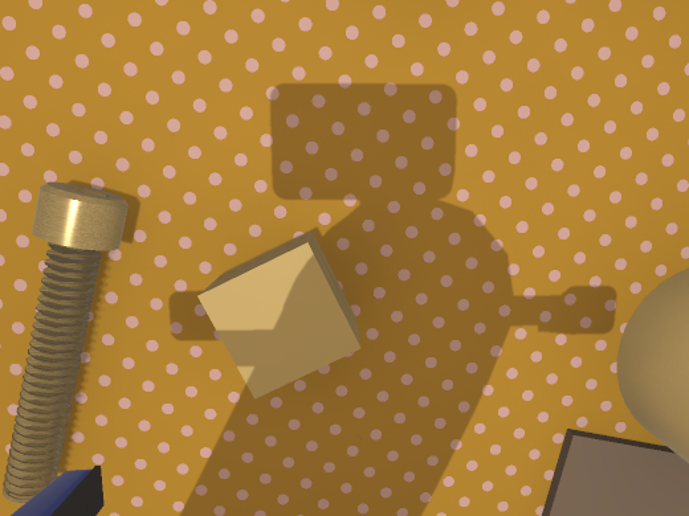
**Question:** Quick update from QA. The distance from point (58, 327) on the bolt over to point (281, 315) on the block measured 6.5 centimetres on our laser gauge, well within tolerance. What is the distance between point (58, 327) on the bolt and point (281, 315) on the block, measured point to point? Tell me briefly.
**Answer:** 6.5 centimetres

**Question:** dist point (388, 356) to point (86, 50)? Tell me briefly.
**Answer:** 12.7 centimetres

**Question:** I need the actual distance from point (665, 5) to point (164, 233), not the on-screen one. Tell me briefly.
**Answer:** 16.3 centimetres

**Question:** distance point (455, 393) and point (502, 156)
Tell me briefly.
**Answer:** 7.7 centimetres

